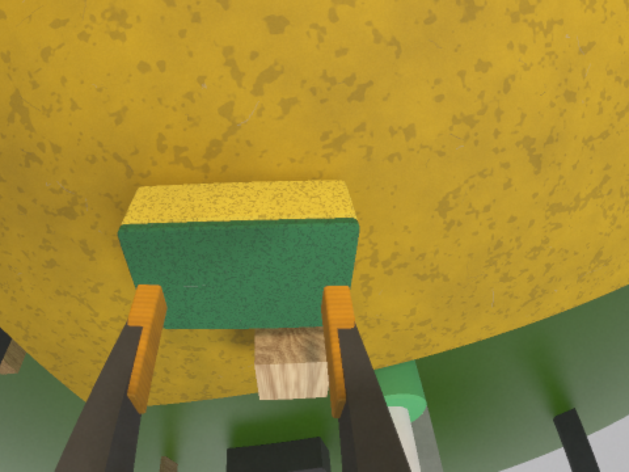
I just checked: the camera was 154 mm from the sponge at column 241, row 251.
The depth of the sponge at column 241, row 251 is 154 mm.
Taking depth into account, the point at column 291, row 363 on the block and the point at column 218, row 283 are 64 mm apart.
